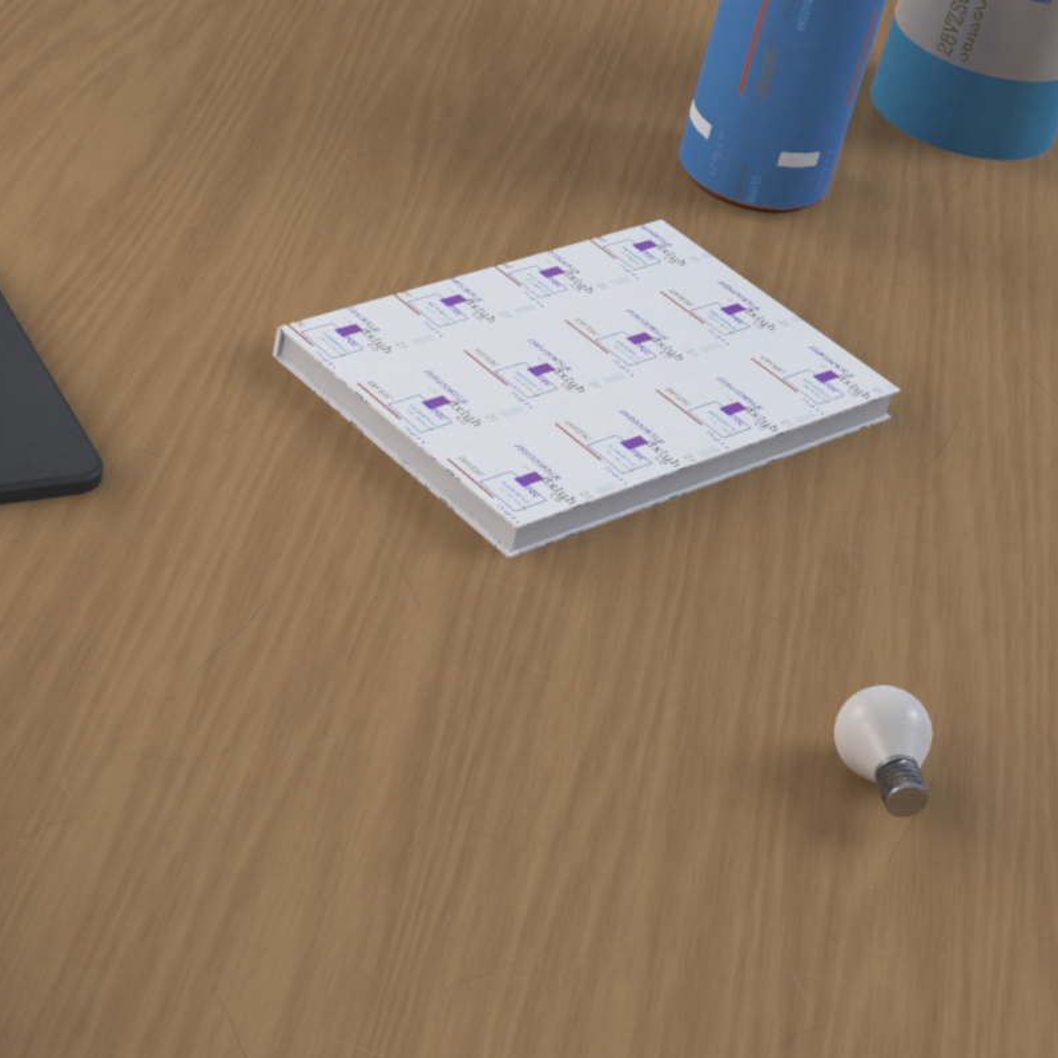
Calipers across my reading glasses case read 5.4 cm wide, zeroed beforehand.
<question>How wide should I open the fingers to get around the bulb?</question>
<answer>2.7 cm.</answer>
